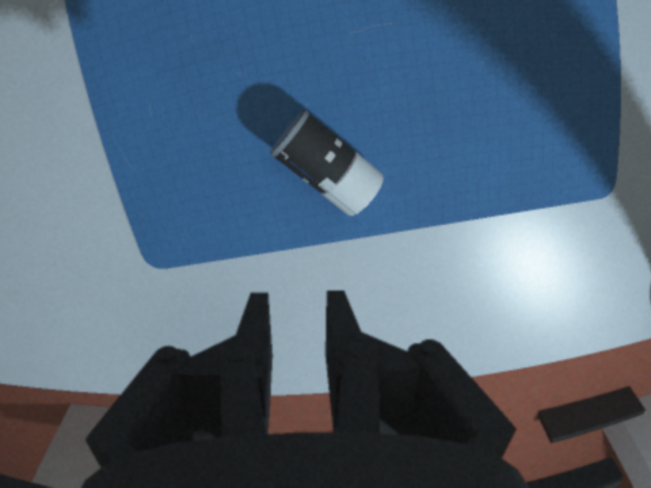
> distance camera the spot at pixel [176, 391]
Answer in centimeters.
~7.8 cm
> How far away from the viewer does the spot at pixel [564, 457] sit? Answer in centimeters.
~212.1 cm
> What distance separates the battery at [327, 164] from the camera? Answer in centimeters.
~22.5 cm
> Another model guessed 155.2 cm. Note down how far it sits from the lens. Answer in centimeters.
~22.5 cm
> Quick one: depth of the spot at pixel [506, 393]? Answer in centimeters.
~174.6 cm
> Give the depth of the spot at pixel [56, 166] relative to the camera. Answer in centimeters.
~24.8 cm
